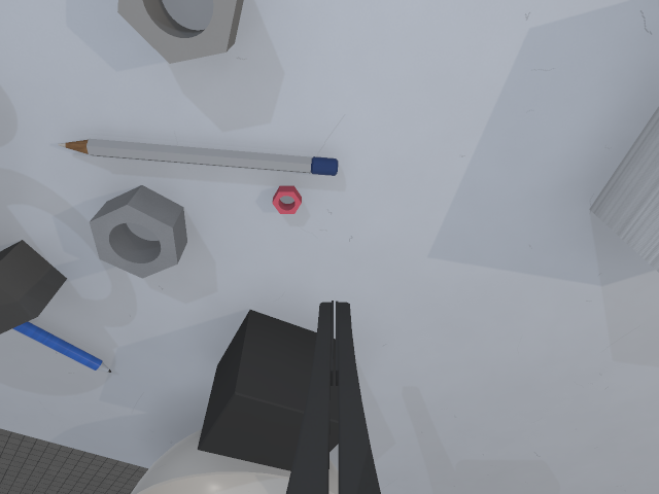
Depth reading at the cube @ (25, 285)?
About 0.212 m
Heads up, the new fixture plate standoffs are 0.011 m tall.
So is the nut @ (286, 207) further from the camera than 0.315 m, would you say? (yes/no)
No
